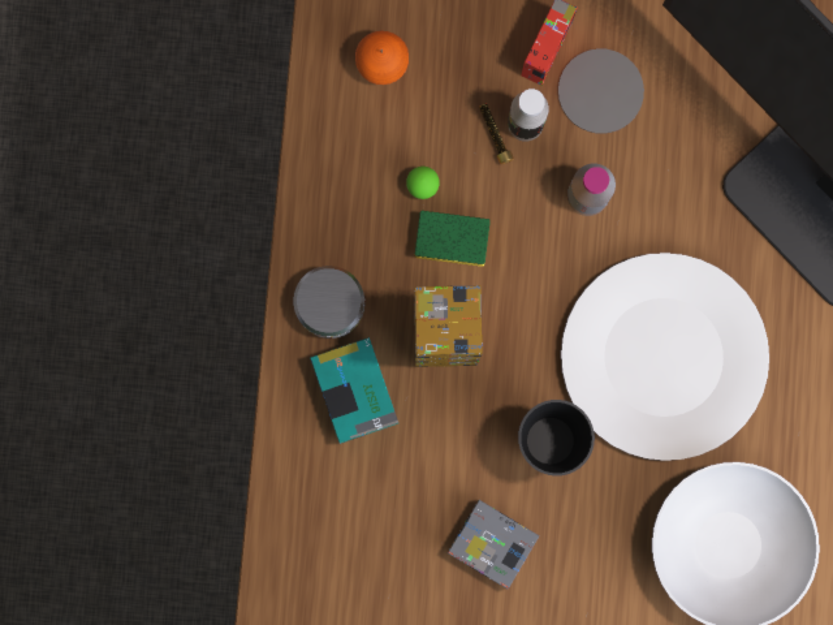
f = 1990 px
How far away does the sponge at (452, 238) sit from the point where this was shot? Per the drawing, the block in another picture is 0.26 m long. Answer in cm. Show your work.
True size ≈ 8.3 cm
Edge pixels: (418, 234), (486, 242)
Size in the image = √((486 − 418)² + (242 − 234)²) = 68 px
Distance from the camera = focal length × true size ÷ size in the image = 1990 × 8.3 ÷ 68 = 242.9 cm
